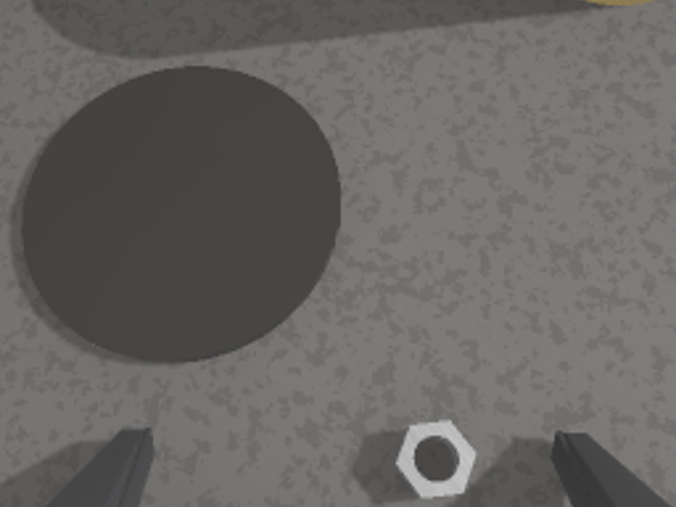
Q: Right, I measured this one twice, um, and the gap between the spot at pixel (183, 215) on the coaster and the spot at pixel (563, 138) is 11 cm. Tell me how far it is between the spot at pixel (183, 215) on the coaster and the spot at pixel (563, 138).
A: 11 cm
